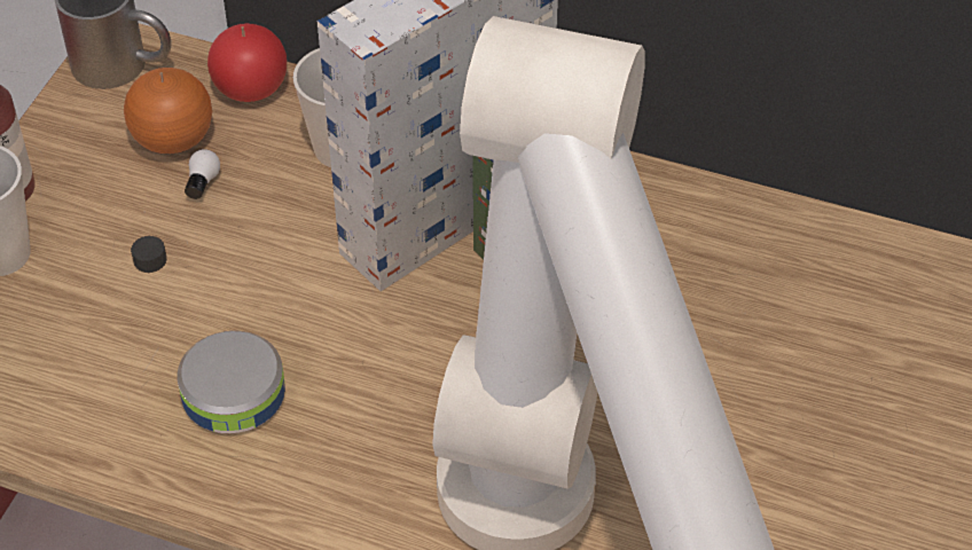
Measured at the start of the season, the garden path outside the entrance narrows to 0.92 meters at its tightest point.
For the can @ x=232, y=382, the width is 0.08 meters.
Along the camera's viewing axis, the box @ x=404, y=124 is 1.46 meters out.
